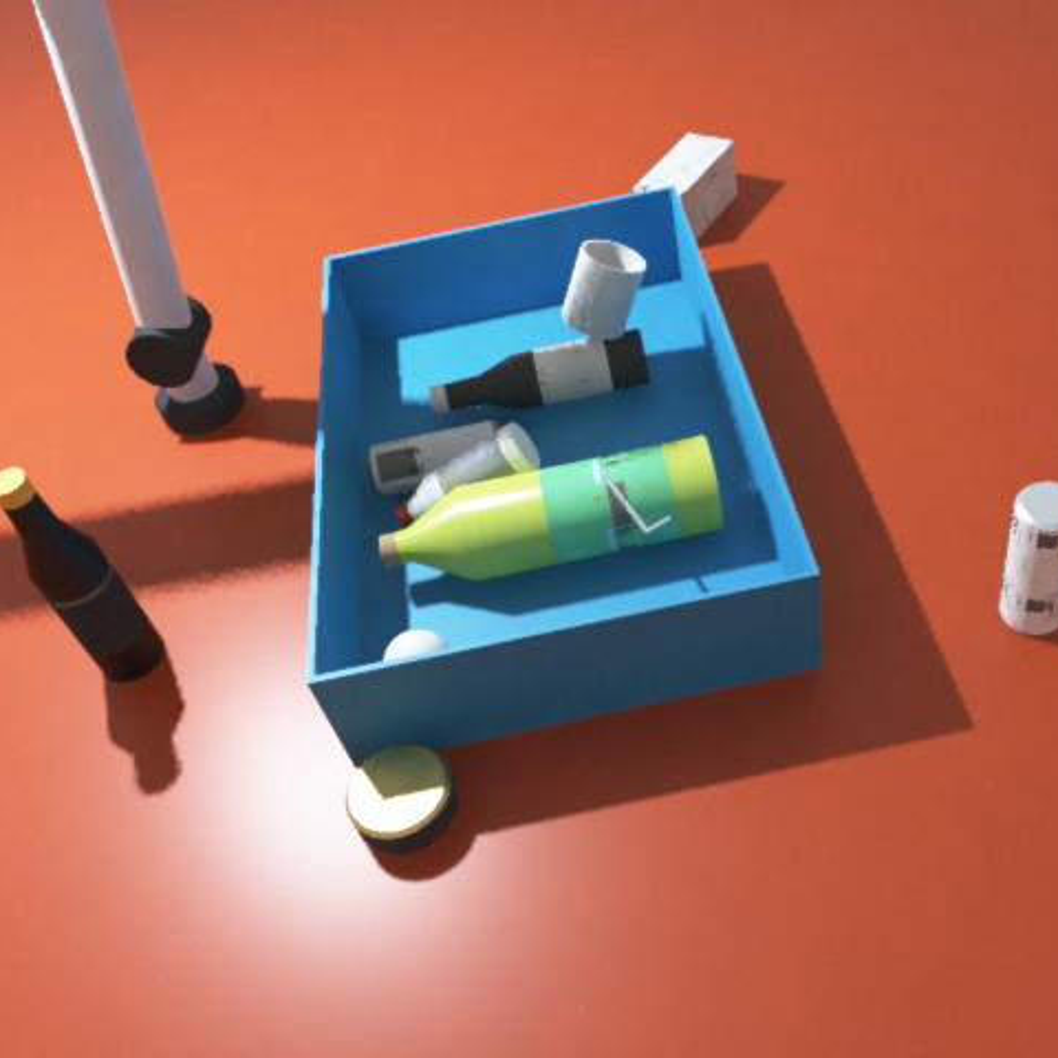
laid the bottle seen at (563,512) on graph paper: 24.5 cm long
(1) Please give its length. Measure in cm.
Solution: 24.5
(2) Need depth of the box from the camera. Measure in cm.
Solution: 110.3
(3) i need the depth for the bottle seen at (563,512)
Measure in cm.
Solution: 81.6
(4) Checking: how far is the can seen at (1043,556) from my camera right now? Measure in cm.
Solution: 70.8
